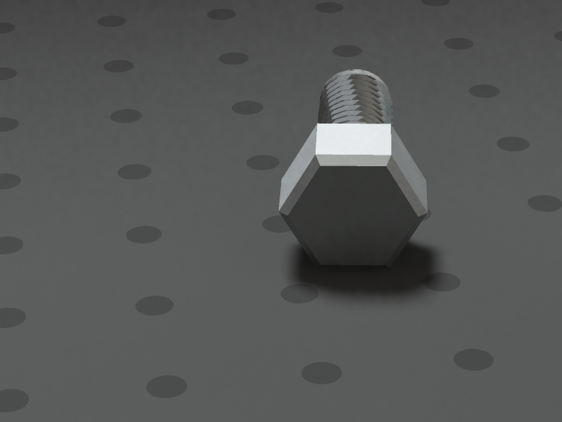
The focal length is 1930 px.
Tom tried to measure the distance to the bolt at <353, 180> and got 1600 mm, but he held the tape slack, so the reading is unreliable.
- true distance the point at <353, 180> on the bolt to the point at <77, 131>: 89 mm.
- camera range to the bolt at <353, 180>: 367 mm.
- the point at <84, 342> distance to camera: 356 mm.
